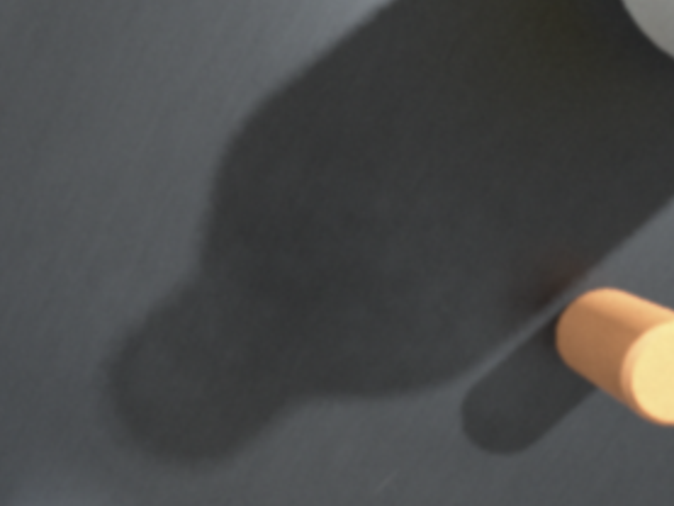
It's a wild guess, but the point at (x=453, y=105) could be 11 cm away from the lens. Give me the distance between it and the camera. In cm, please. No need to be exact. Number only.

14

